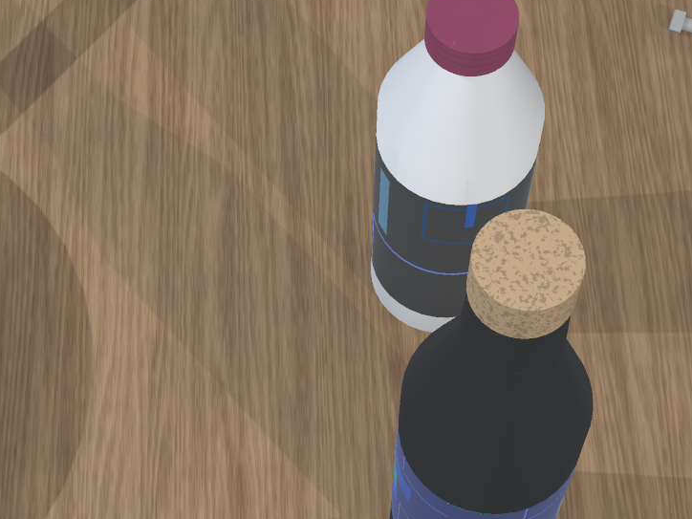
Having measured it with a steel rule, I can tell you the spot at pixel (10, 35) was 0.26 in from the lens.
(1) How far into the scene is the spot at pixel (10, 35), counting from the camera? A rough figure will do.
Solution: It looks closer to 29 in, so I'd double-check that 0.26 in.
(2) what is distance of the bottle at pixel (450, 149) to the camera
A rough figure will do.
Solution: 22 in.
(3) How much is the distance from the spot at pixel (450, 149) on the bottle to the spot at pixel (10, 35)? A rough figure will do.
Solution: 11 in.
